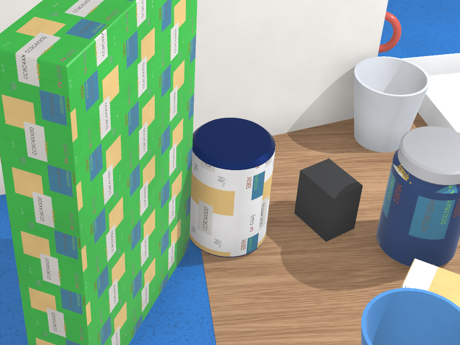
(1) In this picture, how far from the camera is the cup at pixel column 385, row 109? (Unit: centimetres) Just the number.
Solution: 84.8
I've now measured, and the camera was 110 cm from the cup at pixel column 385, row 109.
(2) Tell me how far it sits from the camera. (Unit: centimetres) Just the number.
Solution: 110
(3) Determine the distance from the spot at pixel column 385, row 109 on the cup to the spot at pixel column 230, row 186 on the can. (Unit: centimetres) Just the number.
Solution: 30.5
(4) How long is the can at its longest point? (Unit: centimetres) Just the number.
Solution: 16.3
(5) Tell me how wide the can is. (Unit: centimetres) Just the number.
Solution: 9
